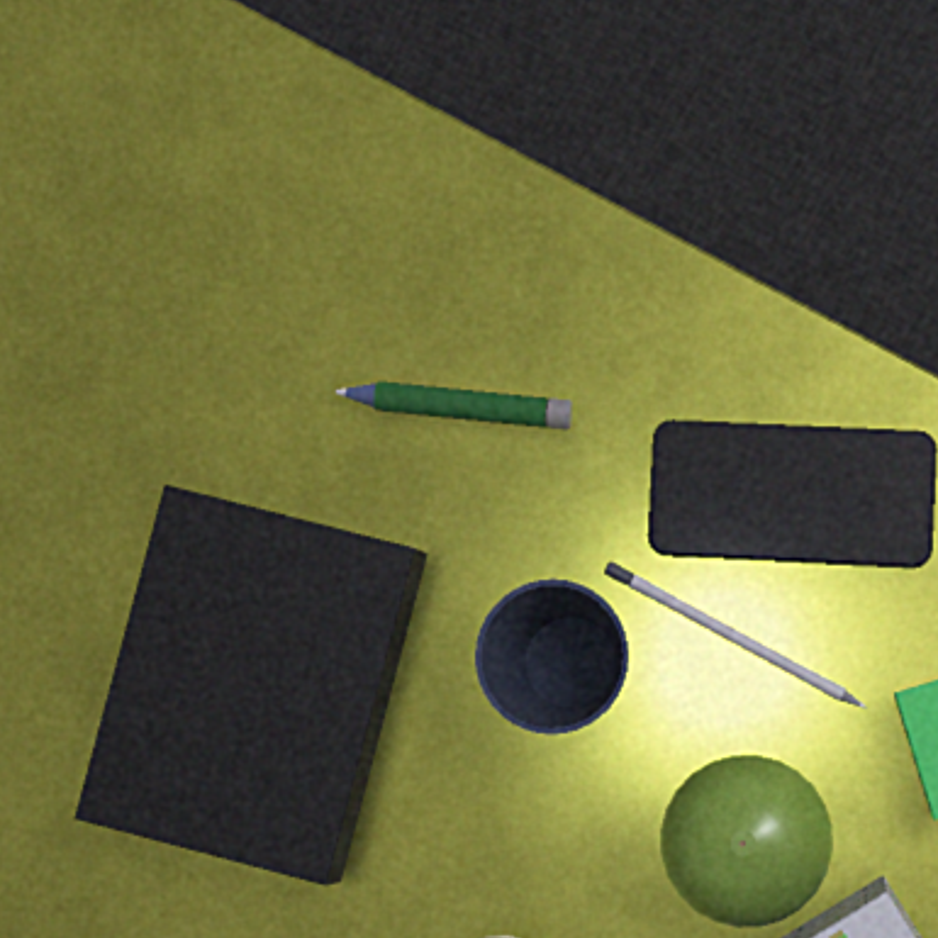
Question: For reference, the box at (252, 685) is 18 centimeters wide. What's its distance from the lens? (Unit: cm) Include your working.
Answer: Physical span = 18.0 cm, as given
Opposite edges: (121, 651), (384, 720)
Span in the image = √((384 - 121)² + (720 - 651)²) = 272 px
Focal length ≈ 2510 px
Depth = focal length · physical span / span in the image = 2510 · 18.0 / 272 = 166.1 cm
